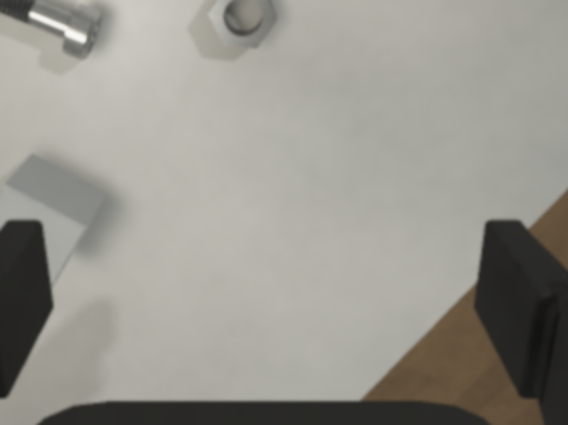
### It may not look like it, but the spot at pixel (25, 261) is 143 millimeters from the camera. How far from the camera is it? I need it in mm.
143

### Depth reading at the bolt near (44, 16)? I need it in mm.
277

